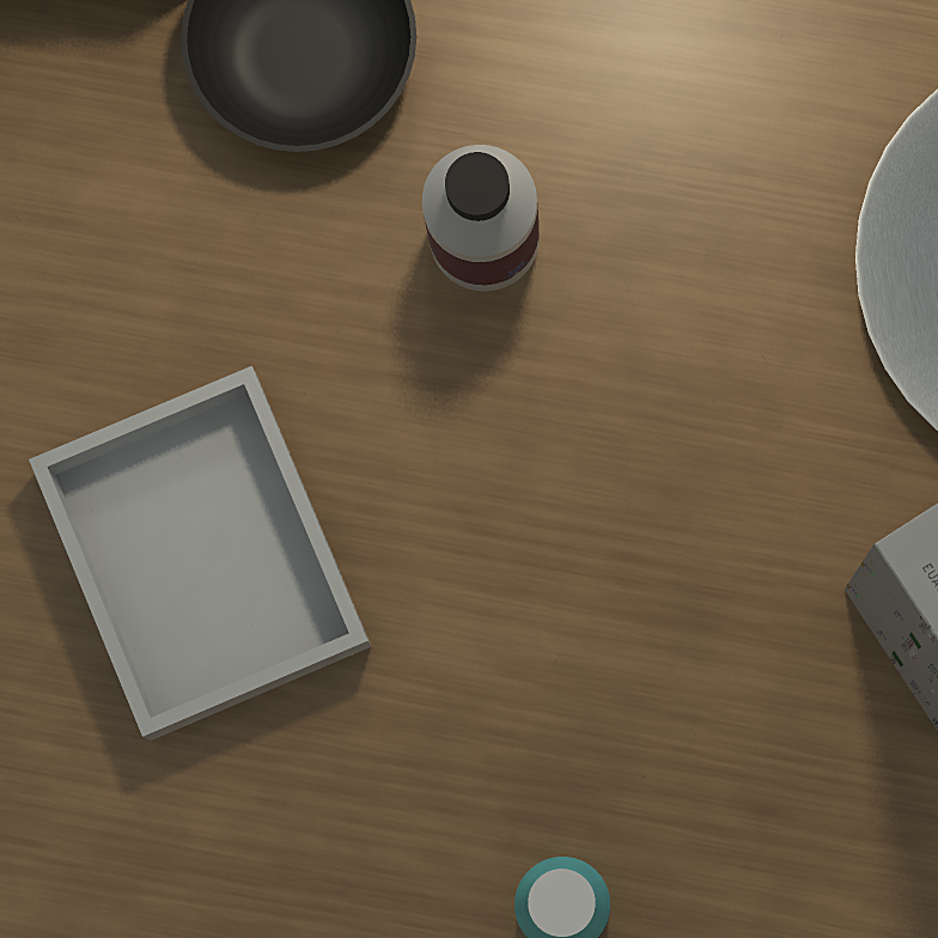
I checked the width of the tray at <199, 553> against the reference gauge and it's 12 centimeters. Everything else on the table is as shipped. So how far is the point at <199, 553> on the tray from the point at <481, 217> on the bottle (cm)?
I get 23 centimetres.
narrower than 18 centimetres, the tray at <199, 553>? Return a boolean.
true
